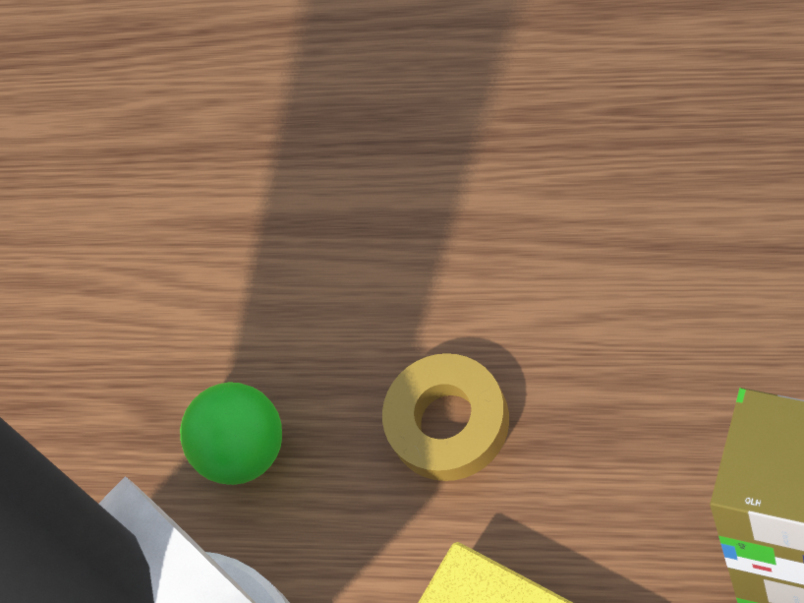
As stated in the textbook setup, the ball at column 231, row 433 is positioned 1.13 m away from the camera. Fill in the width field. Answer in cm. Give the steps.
Distance ≈ 113.0 cm (as stated)
Opposite edges: (195, 469), (267, 397)
Apparent span = √((267 - 195)² + (469 - 397)²) = 102 px
Focal length ≈ 2100 px
Physical span = distance · apparent span / focal length = 113.0 · 102 / 2100 = 5.5 cm
